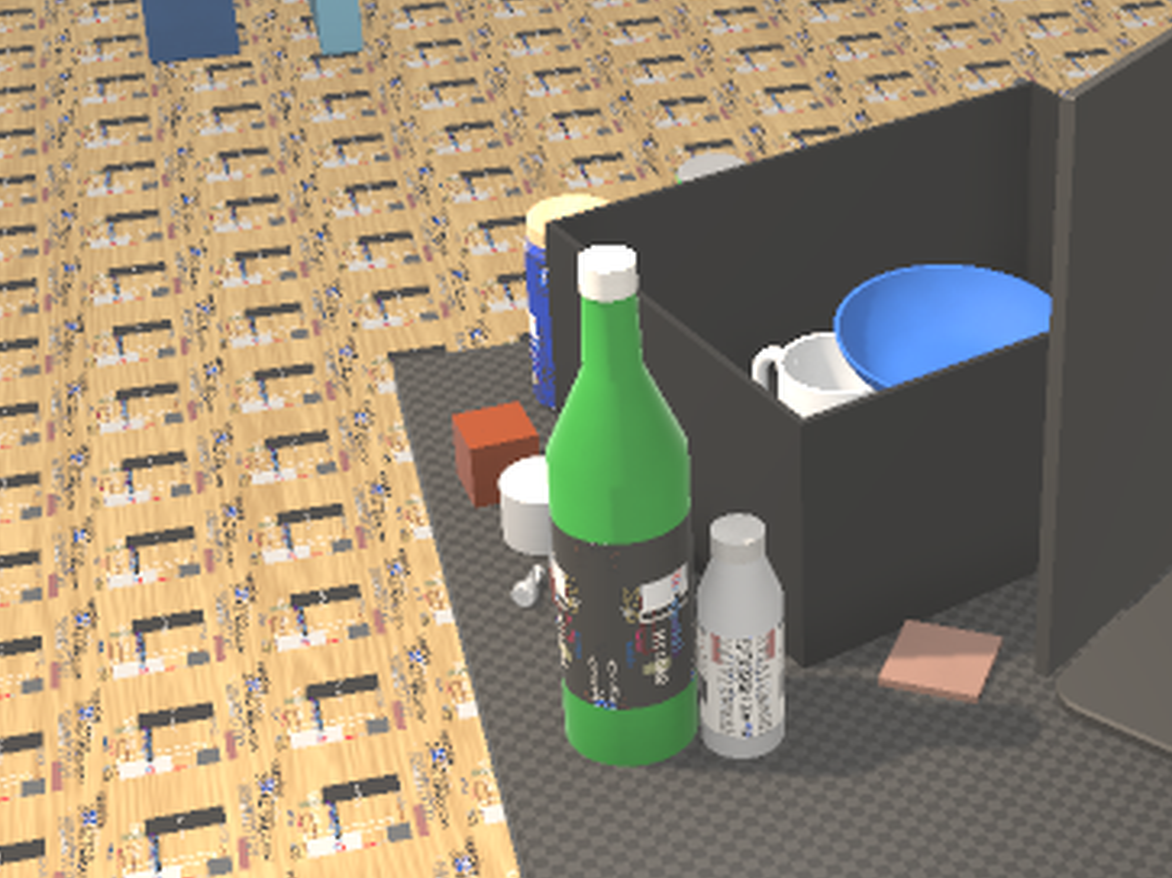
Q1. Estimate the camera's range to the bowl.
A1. 161 centimetres

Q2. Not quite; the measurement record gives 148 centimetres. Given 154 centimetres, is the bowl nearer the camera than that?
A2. yep

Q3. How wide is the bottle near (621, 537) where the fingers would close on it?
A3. 7 centimetres

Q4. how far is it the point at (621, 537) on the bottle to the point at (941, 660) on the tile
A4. 23 centimetres

